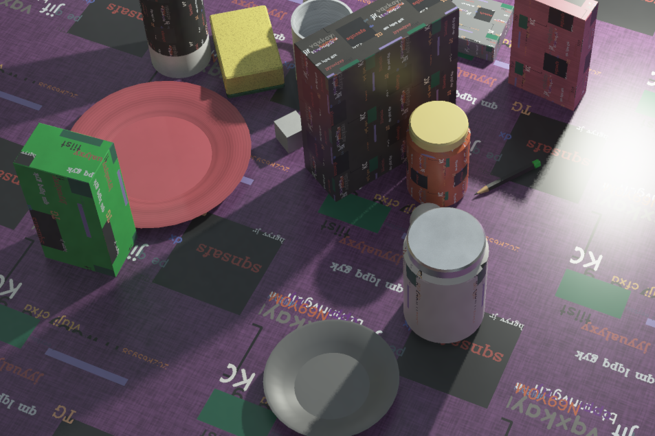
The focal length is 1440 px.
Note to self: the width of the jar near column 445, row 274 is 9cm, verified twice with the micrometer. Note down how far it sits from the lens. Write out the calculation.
Real size: about 9.0 cm (as stated)
Endpoints: (403, 275), (486, 275)
Apparent size = 486 - 403 = 83 px
Distance = focal length * real size / apparent size = 1440 * 9.0 / 83 = 156.1 cm
